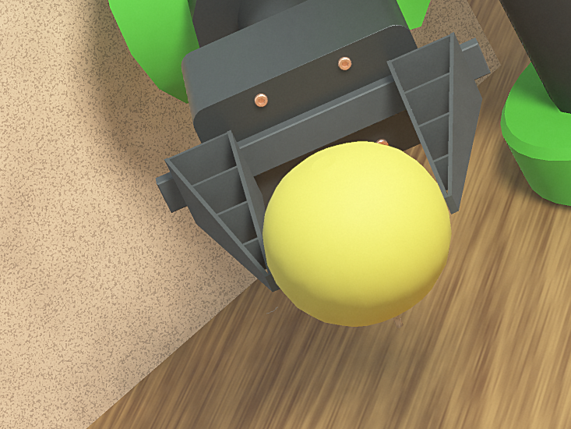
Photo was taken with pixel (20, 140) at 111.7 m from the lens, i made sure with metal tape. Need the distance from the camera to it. 111.7 m can't be right. It looks like about 111.7 centimeters.
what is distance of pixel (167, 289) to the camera 117.3 centimeters.
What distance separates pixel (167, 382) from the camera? 116 centimeters.
